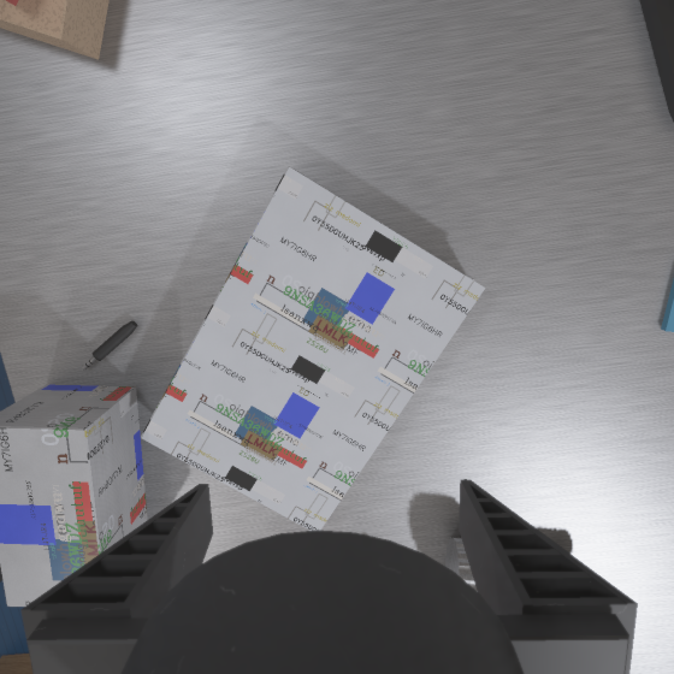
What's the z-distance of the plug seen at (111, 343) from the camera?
In camera coordinates, the plug seen at (111, 343) has a depth of 0.356 metres.
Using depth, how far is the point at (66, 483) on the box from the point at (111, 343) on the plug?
The point at (66, 483) on the box and the point at (111, 343) on the plug are 0.093 metres apart.
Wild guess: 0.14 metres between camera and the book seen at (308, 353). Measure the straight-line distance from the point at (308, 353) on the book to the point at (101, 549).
The direct distance between the point at (308, 353) on the book and the point at (101, 549) works out to 0.174 metres.
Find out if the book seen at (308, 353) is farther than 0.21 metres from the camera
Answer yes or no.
Yes.
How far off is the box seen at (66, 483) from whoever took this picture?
The range from the camera to the box seen at (66, 483) is 0.311 metres.
